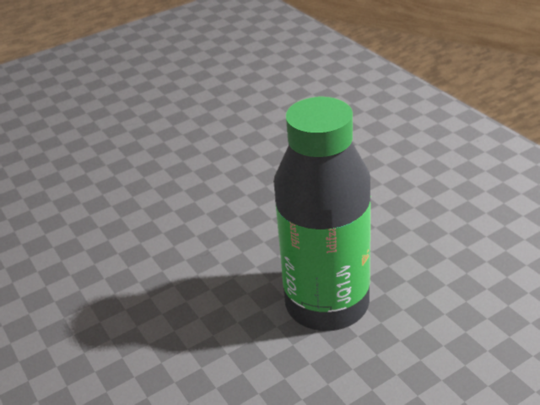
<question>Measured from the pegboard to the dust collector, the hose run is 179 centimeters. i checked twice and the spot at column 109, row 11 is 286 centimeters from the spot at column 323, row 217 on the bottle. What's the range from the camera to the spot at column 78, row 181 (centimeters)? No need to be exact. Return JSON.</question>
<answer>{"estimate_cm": 51}</answer>
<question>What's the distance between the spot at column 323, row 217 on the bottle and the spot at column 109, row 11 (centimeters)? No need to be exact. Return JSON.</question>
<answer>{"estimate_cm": 286}</answer>
